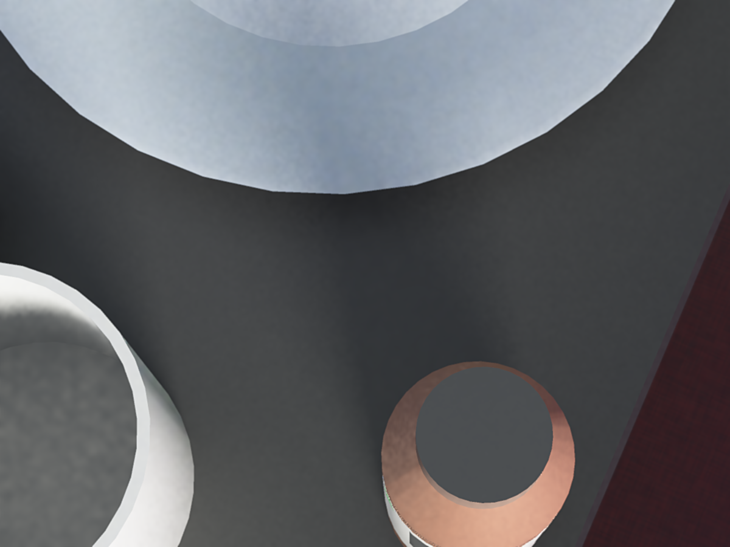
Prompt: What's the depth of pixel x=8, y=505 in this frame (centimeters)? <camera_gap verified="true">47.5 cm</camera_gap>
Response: 47.5 cm

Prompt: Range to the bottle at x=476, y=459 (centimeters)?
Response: 36.6 cm

